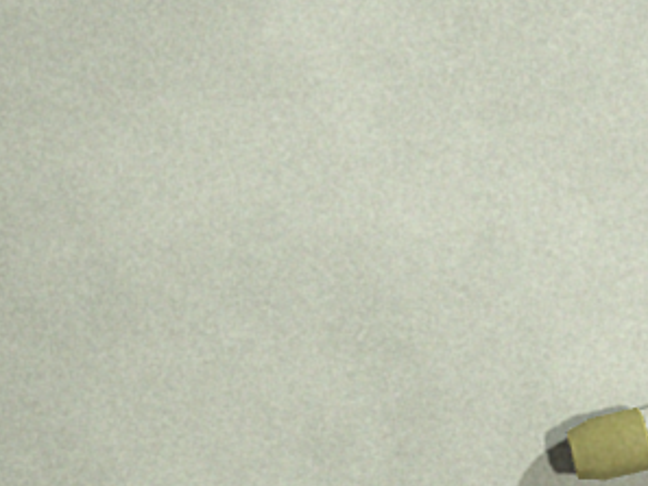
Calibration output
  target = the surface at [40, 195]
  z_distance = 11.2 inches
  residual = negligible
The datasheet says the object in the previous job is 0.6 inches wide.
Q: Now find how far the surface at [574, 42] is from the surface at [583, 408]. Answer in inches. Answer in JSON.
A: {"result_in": 3.4}
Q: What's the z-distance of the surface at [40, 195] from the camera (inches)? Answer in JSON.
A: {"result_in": 11.2}
